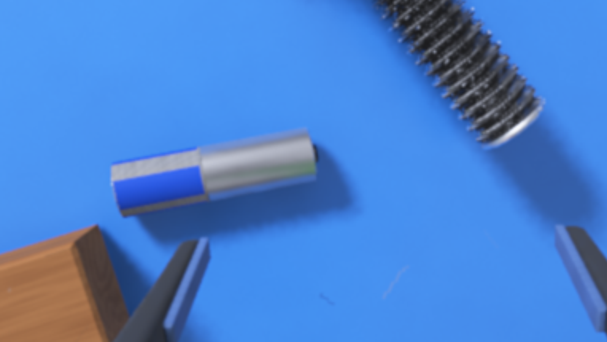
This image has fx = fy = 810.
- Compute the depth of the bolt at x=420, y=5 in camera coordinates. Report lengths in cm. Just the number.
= 18.8
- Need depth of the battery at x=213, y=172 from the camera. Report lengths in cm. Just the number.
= 20.3
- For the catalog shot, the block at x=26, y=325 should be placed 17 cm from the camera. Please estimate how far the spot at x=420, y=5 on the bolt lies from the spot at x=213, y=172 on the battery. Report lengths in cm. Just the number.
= 6.5
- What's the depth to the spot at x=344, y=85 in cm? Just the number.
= 21.9
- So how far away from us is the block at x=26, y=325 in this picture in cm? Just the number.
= 18.3
